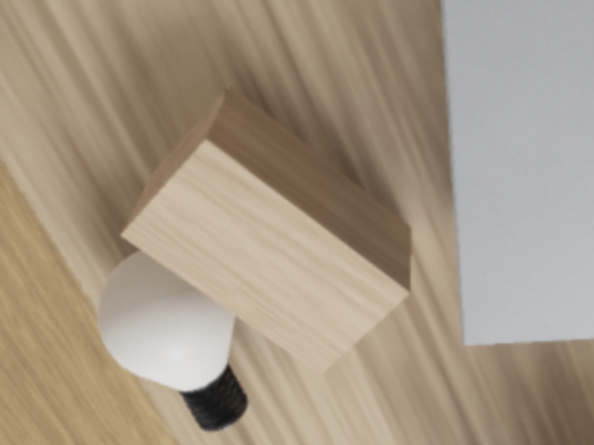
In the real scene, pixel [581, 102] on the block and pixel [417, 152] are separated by 8cm, point to point.
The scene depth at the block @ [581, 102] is 20.4cm.
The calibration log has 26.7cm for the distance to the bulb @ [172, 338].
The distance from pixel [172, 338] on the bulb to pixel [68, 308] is 113.8cm.
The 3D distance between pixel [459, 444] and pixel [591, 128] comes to 15.1cm.
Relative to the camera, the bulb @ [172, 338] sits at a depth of 26.7cm.
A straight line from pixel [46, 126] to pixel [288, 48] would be 7cm long.
